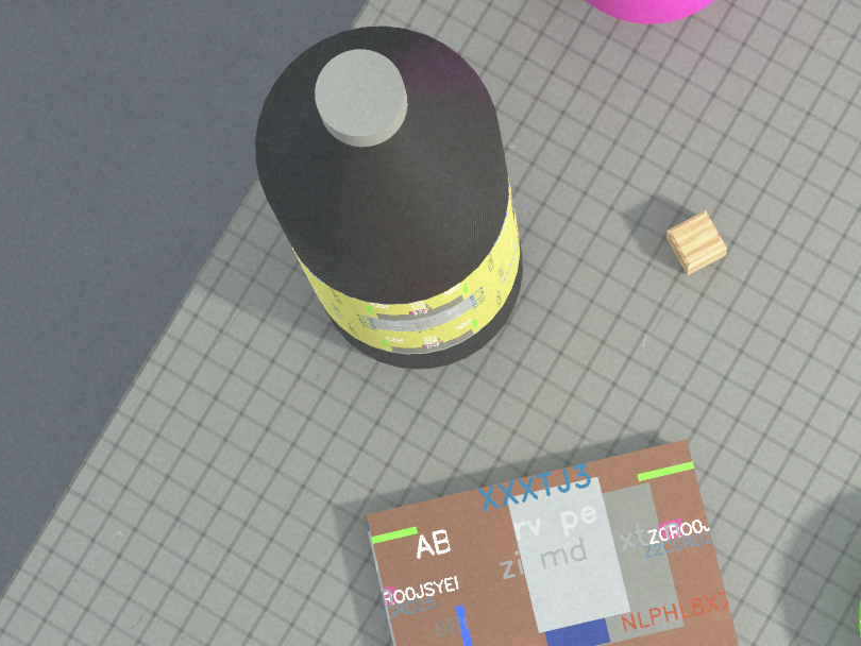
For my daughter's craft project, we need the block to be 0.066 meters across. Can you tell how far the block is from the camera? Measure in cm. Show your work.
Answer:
True span ≈ 1.9 cm
Opposite edges: (676, 253), (716, 232)
Span in pixels = sqrt((716 - 676)^2 + (253 - 232)^2) = 45 px
Focal length ≈ 3330 px
Distance from the camera = focal length * true span / span in pixels = 3330 * 1.9 / 45 = 140.6 cm
